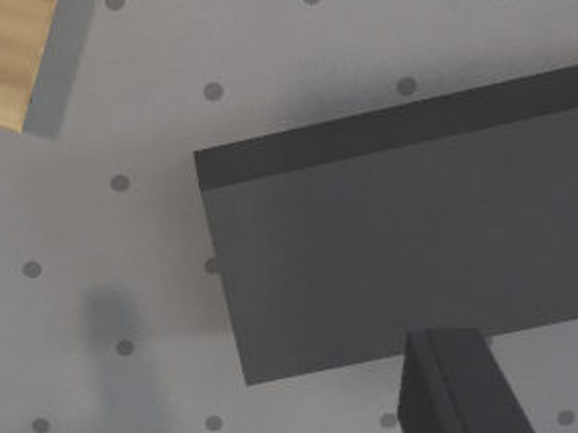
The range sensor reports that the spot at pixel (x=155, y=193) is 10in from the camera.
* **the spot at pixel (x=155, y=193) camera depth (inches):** 10
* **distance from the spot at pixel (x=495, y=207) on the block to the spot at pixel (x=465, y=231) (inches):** 0.3
